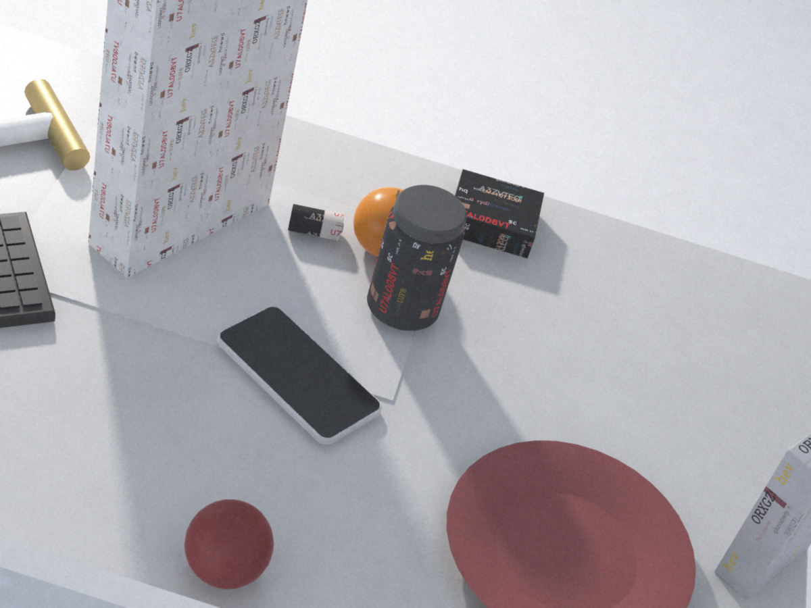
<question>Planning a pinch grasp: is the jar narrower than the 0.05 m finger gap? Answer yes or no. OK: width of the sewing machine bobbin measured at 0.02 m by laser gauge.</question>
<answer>No</answer>
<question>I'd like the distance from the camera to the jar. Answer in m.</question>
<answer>1.29 m</answer>
